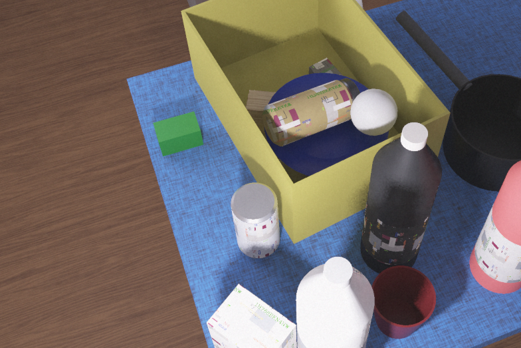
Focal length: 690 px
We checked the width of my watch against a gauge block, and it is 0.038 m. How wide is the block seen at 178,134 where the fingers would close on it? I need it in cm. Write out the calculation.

Distance ≈ 114.4 cm
Opposite edges: (158, 139), (199, 127)
Apparent span = √((199 − 158)² + (139 − 127)²) = 43 px
Real span = distance × apparent span ÷ focal length = 114.4 × 43 ÷ 690 = 7.1 cm
